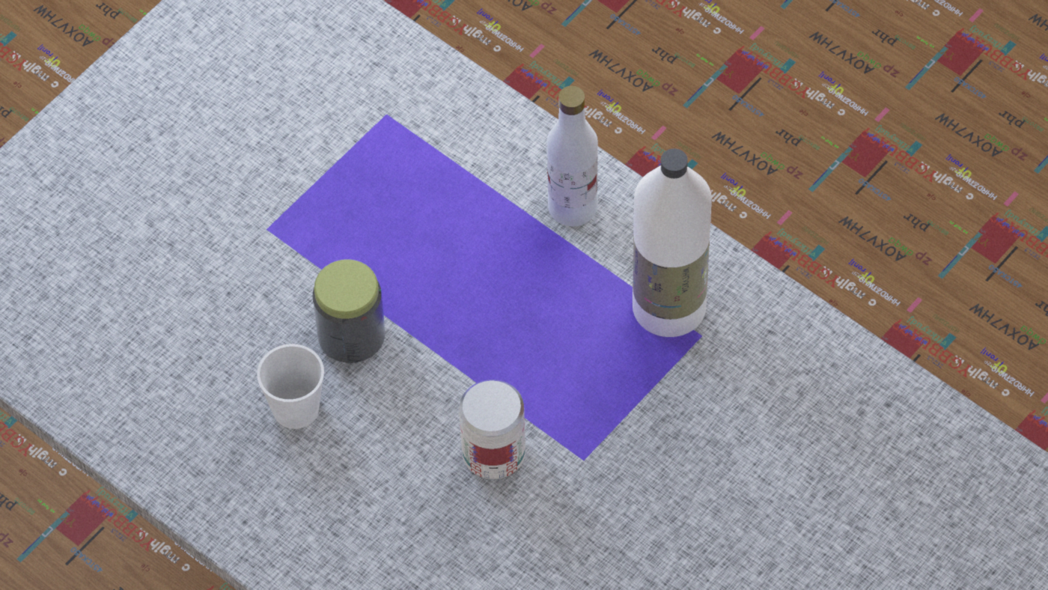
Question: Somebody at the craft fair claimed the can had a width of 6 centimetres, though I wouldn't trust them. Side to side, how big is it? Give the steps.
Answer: Distance ≈ 402.3 cm
Edges: (460, 430), (524, 428)
Span in pixels = sqrt((524 - 460)^2 + (430 - 428)^2) = 64 px
Focal length ≈ 3540 px
Physical span = distance * span in pixels / focal length = 402.3 * 64 / 3540 = 7.3 cm
